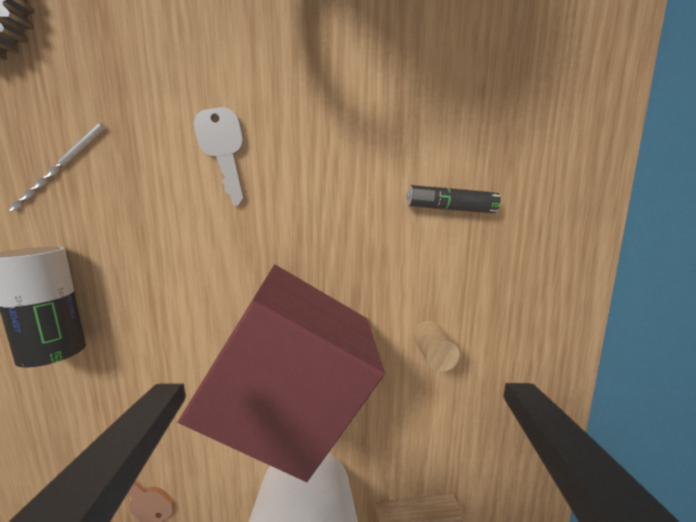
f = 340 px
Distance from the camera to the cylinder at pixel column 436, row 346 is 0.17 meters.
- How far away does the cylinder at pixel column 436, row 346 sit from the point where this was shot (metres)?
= 0.17
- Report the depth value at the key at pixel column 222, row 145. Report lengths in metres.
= 0.162
